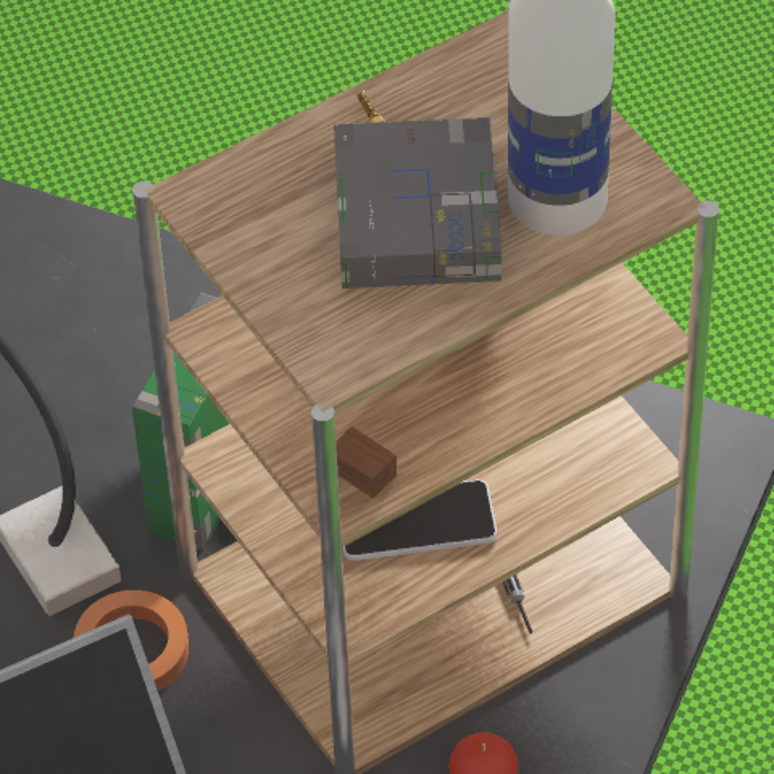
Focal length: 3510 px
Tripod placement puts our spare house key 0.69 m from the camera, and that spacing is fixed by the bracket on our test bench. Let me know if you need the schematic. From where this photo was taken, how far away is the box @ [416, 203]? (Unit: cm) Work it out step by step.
Physical span ≈ 13.5 cm
Edge pixels: (339, 206), (495, 199)
Span in the image = √((495 - 339)² + (206 - 199)²) = 156 px
Depth = focal length × physical span / span in the image = 3510 × 13.5 / 156 = 303.8 cm
